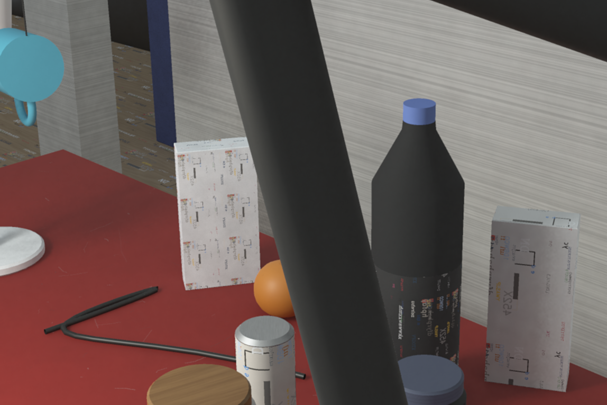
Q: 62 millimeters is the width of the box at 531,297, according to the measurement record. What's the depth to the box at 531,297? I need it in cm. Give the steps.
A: Actual span ≈ 6.2 cm (as stated)
Edges: (488, 295), (573, 302)
Apparent span = sqrt((573 - 488)^2 + (302 - 295)^2) = 85 px
Focal length ≈ 1140 px
Depth = focal length * actual span / apparent span = 1140 * 6.2 / 85 = 83.2 cm
